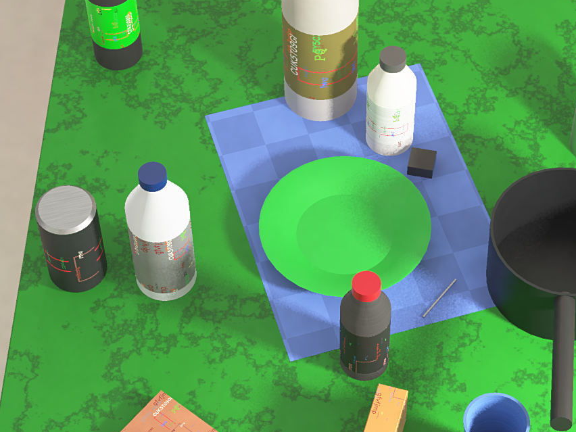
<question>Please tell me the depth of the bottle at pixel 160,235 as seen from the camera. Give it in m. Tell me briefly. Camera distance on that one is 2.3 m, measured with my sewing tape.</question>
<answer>That's 2.3 m.</answer>
